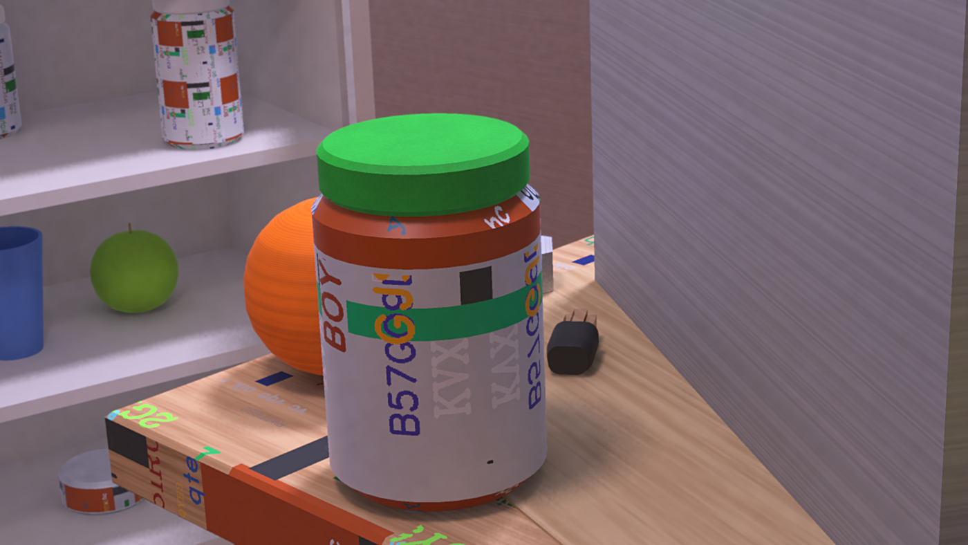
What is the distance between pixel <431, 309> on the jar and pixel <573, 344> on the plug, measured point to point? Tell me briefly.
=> Somewhere around 5.1 inches.
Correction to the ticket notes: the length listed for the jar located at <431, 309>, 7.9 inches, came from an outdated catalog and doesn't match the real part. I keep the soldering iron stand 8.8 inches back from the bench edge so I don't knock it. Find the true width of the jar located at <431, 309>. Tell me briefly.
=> Probably around 2.6 inches.
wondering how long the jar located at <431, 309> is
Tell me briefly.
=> 4.8 inches.
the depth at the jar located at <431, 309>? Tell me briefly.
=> It's 20.4 inches away.
